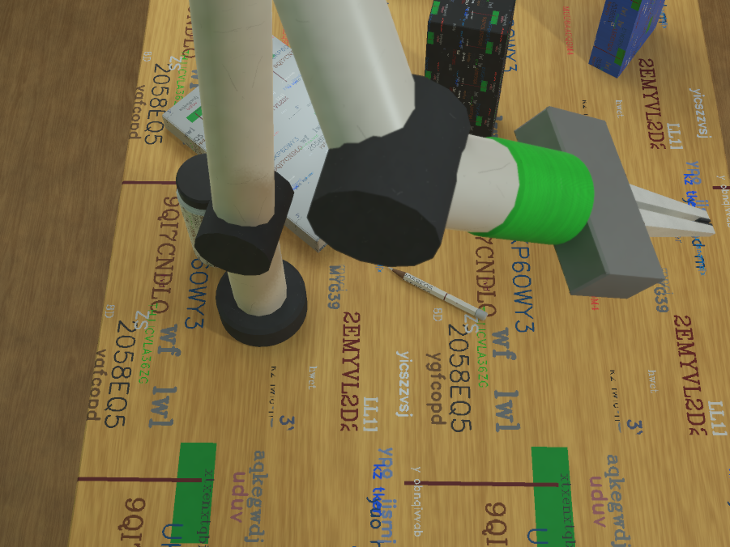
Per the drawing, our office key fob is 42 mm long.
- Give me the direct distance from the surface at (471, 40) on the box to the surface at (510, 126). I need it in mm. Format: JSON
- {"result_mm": 203}
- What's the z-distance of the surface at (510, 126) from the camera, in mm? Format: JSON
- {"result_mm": 1150}
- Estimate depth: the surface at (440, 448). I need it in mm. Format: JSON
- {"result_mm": 971}
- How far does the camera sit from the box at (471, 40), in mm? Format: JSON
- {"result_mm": 964}
